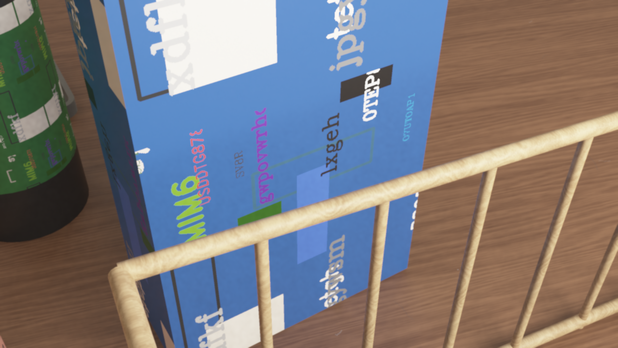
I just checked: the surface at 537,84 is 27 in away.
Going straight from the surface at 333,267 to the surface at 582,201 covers 9.4 in.
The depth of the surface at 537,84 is 27 in.
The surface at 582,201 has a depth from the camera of 21.8 in.
